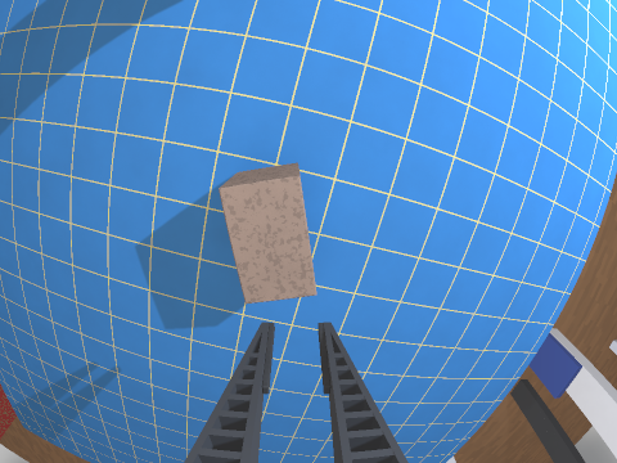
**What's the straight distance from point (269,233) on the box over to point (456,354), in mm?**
297 millimeters.

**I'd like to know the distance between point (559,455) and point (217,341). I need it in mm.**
2103 millimeters.

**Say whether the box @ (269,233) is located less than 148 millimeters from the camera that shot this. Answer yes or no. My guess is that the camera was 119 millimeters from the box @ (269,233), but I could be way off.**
No.

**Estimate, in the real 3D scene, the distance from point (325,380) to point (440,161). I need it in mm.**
225 millimeters.

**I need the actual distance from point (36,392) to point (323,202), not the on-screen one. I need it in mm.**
607 millimeters.

